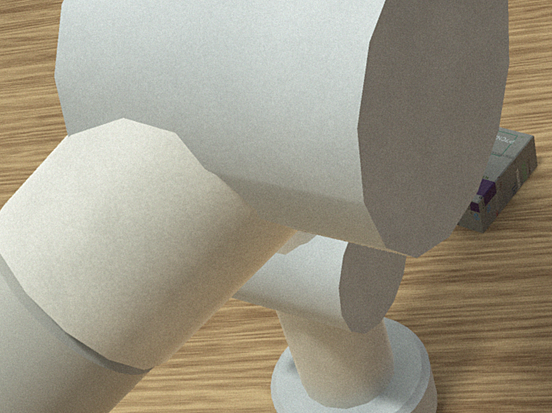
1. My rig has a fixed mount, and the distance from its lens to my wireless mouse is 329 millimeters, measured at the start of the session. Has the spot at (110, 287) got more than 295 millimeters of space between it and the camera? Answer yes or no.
no
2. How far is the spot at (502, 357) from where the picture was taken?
655 millimeters
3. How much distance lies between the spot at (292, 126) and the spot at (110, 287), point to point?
56 millimeters
